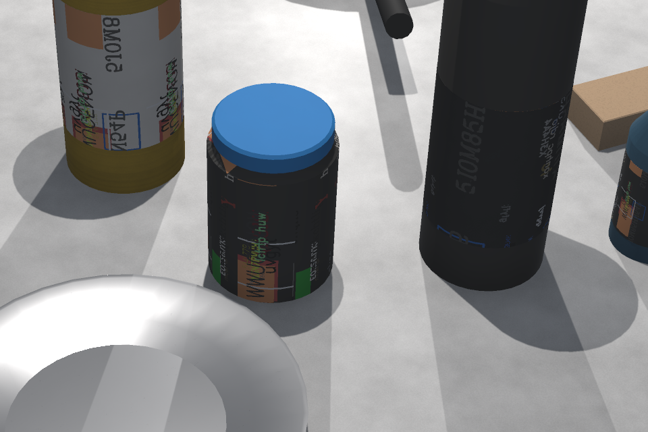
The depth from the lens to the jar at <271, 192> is 1.001 meters.
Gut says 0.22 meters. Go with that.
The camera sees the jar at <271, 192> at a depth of 1.001 meters.
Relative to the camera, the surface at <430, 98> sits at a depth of 1.253 meters.
